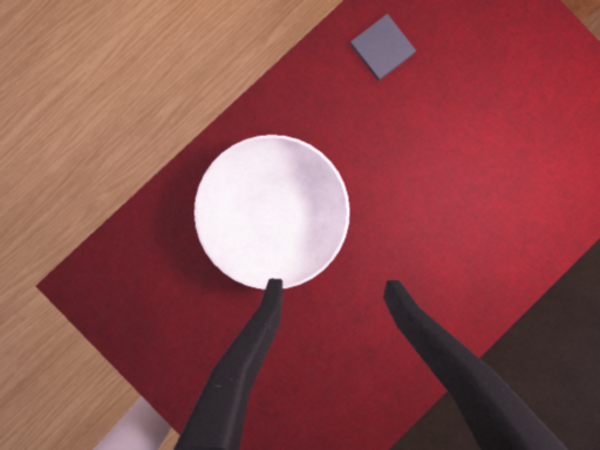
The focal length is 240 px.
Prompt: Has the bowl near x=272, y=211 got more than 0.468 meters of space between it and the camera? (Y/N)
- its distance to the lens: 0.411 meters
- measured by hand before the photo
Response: N

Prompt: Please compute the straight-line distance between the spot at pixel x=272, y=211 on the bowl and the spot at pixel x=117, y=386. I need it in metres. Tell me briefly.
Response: Straight line: 1.521 meters.

